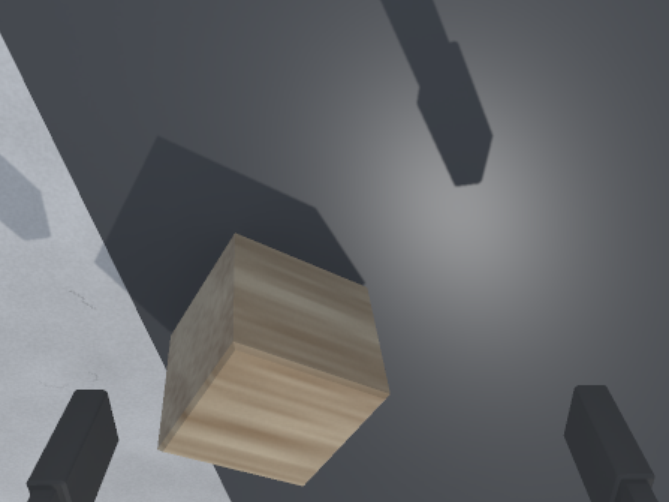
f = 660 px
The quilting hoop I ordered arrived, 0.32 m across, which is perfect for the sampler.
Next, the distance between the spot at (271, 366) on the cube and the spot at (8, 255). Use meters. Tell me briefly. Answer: 0.063 m or so.
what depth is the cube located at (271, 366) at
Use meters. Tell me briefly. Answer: Somewhere near 0.117 m.
